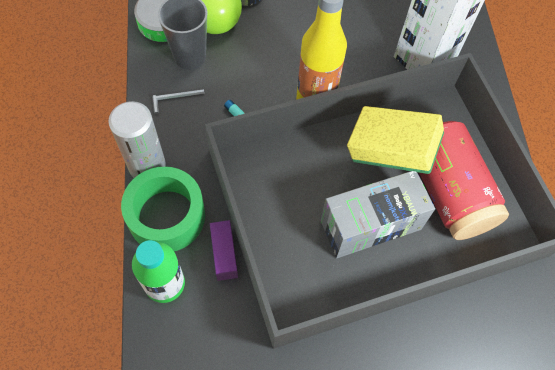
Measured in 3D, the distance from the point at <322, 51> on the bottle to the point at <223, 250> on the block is 11.3 in.
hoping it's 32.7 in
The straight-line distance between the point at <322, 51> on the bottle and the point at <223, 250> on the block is 11.3 in.
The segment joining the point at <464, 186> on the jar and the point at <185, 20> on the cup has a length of 18.8 in.
